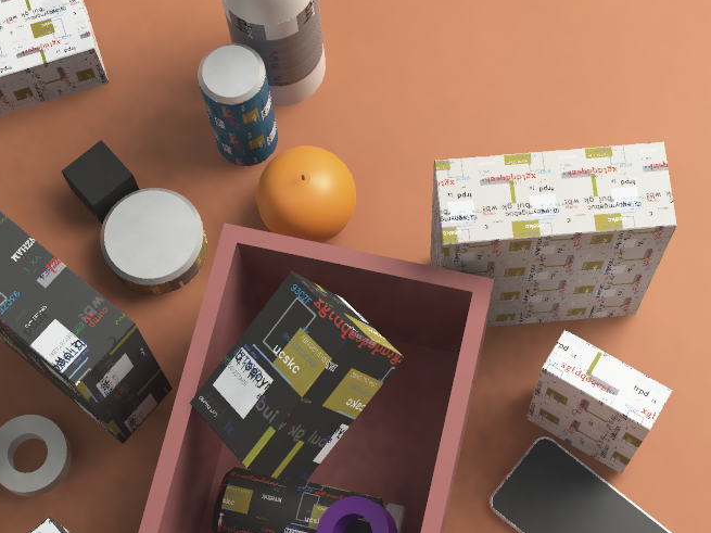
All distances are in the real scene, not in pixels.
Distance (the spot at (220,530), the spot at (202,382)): 13.5 cm
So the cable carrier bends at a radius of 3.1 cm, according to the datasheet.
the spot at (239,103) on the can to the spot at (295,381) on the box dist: 26.7 cm
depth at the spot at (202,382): 110.9 cm
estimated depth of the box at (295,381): 104.4 cm
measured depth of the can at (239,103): 120.9 cm
